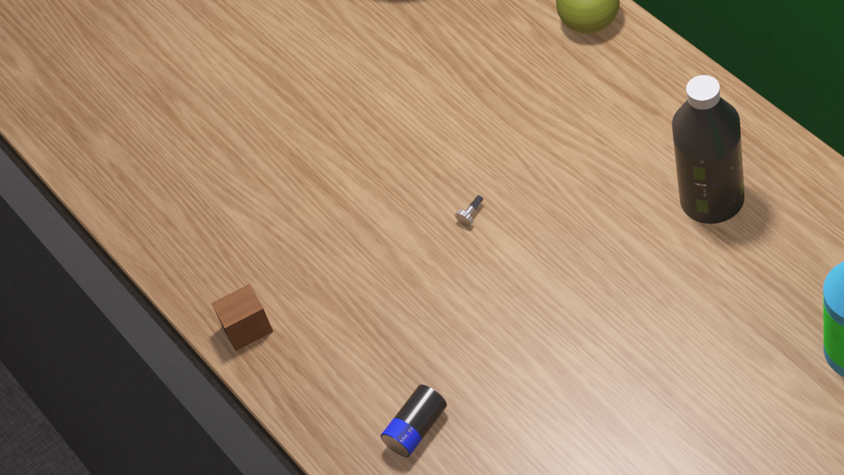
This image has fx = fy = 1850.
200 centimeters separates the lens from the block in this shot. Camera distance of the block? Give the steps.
Distance from the camera = 200.0 cm, as given
Answer: 200.0 cm
